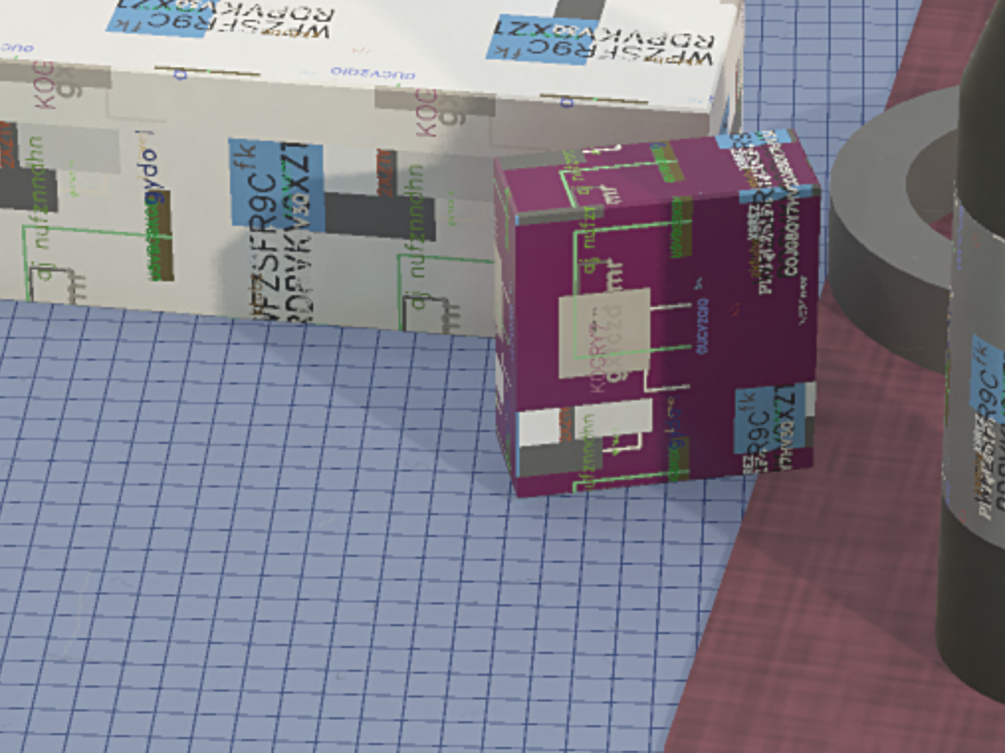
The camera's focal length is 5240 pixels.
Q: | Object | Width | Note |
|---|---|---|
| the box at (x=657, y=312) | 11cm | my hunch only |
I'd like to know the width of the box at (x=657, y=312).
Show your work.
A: Distance ≈ 119.3 cm
Edges: (496, 328), (817, 297)
Apparent span = √((817 - 496)² + (328 - 297)²) = 322 px
Physical span = distance × apparent span / focal length = 119.3 × 322 / 5240 = 7.3 cm
